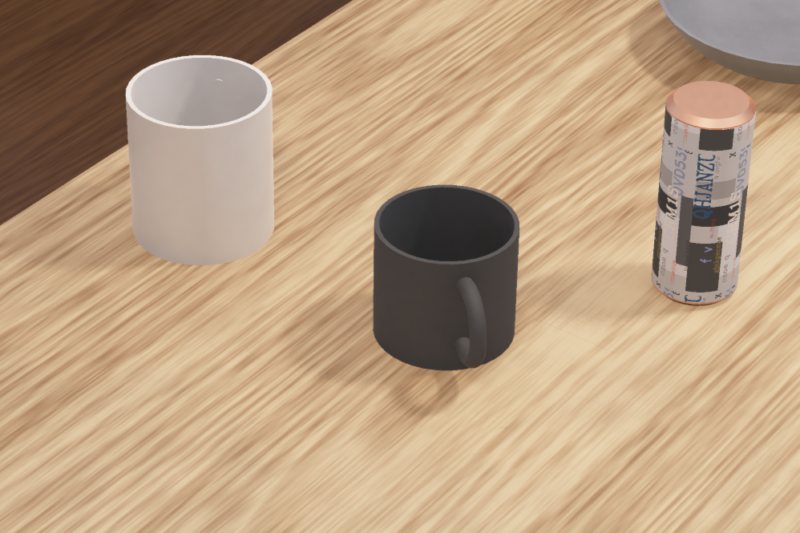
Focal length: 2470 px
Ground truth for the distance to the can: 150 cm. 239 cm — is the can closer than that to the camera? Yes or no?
yes
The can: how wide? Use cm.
5
